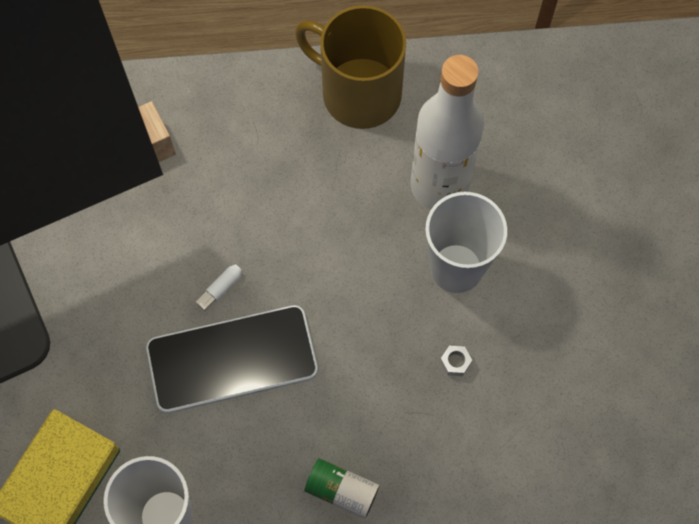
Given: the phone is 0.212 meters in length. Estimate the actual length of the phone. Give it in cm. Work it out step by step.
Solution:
True span ≈ 21.2 cm (from the question)
So the length is 21.2 cm.
